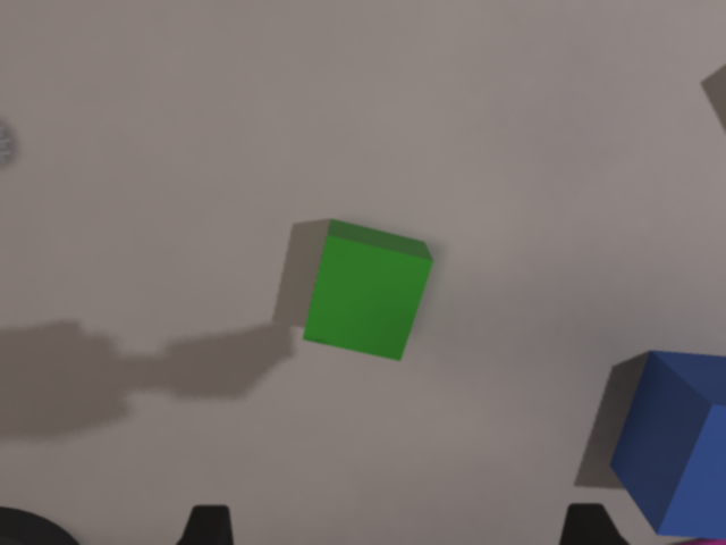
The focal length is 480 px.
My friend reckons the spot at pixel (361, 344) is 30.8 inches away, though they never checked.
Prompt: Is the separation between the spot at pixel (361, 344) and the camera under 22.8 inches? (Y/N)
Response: Y

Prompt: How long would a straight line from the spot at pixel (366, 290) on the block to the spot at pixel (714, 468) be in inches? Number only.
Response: 6.7

